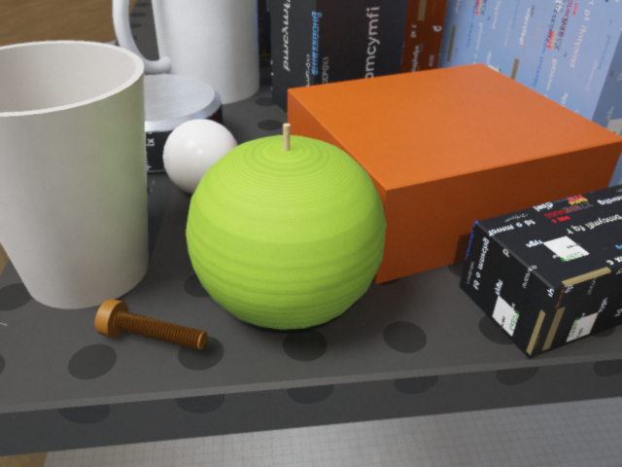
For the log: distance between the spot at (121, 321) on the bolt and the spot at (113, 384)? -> Around 26 mm.
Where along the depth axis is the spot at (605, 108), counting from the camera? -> Estimated at 305 mm.
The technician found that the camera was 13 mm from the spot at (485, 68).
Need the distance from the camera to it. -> It looks closer to 359 mm, so I'd double-check that 13 mm.
